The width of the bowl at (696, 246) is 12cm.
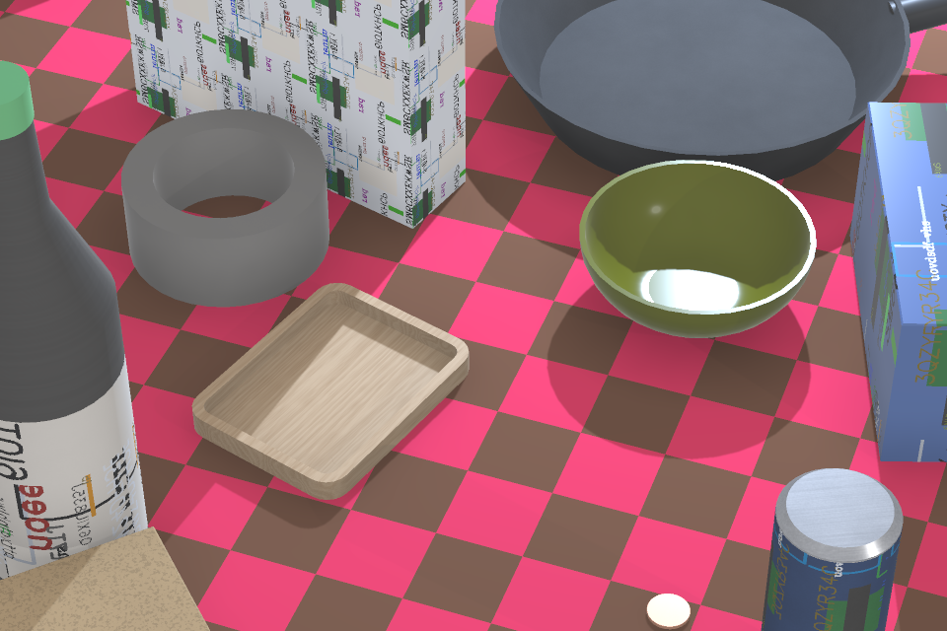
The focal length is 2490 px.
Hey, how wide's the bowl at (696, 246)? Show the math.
Actual size = 12.0 cm (your figure)
No estimate is needed, so the answer is 12.0 cm.
